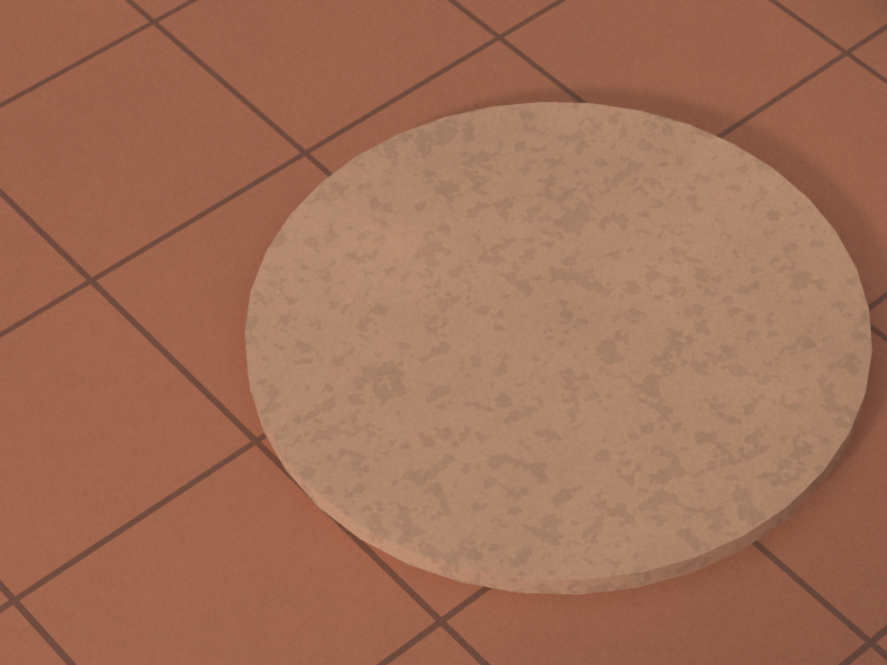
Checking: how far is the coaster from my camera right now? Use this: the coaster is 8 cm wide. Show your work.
Actual span ≈ 8.0 cm (as stated)
Edge pixels: (246, 348), (871, 348)
Span in pixels = 871 − 246 = 625 px
Focal length ≈ 2310 px
Depth = focal length × actual span ÷ span in pixels = 2310 × 8.0 ÷ 625 = 29.6 cm
